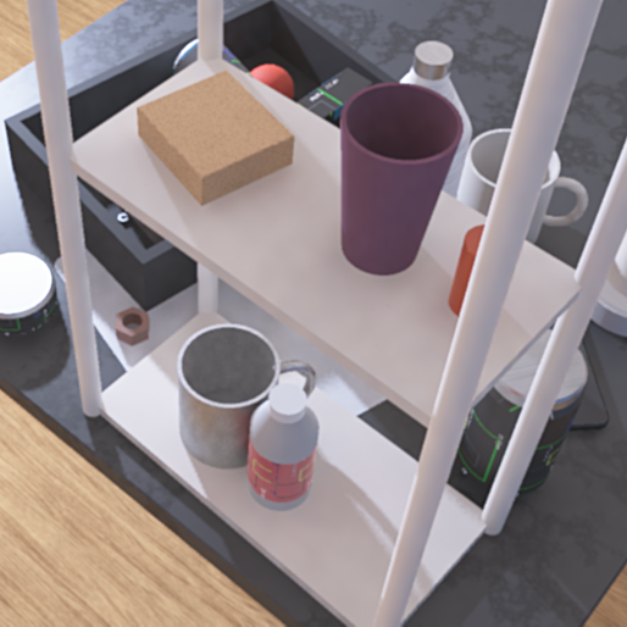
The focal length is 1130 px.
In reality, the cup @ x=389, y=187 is 62 millimeters wide.
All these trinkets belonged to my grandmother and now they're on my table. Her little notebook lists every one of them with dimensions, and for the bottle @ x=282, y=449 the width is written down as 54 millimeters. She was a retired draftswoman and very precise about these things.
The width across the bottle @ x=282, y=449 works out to 54 millimeters.
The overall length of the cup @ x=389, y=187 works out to 121 millimeters.
